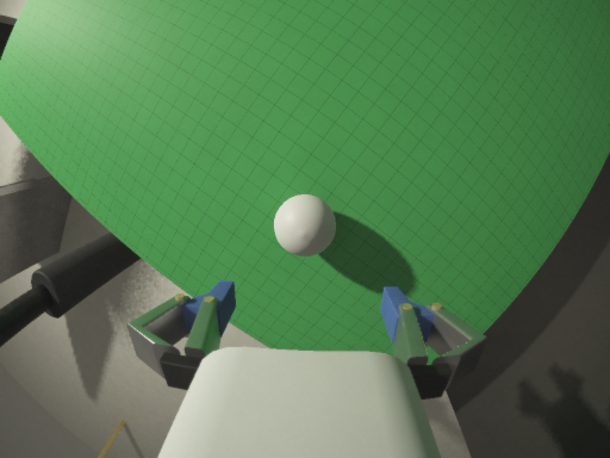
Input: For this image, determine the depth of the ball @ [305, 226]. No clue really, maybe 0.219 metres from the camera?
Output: I'd say 0.238 metres.
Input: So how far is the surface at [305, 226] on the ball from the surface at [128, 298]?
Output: About 1.69 metres.
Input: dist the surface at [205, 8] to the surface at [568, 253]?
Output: Roughly 0.76 metres in a straight line.
